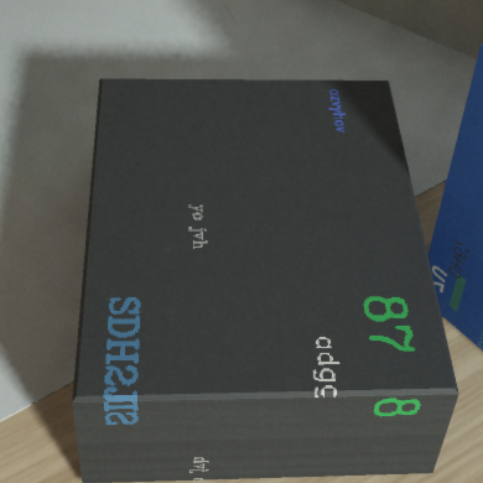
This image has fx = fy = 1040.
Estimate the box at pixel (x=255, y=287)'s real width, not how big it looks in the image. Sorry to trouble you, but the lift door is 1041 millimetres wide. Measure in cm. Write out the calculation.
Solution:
Depth ≈ 20.6 cm
Edge pixels: (83, 281), (432, 281)
Size in the image = 432 - 83 = 349 px
Physical size = depth * size in the image / focal length = 20.6 * 349 / 1040 = 6.9 cm
